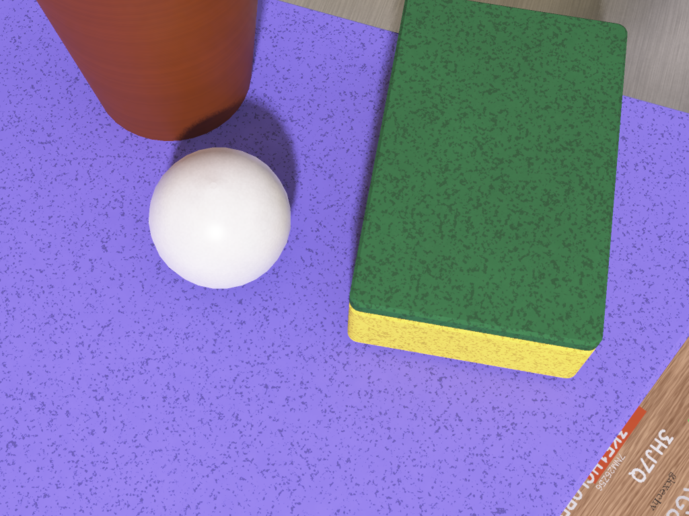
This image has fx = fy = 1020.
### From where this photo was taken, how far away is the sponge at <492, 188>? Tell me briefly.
Somewhere near 30.1 centimetres.

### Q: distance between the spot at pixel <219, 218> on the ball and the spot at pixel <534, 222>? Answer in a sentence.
It comes to 9.1 centimetres.

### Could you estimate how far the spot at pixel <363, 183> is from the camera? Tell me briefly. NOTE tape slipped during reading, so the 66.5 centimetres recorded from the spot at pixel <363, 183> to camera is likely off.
34 centimetres from the camera.

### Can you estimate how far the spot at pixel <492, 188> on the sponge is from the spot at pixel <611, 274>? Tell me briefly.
About 5.6 centimetres, straight-line.

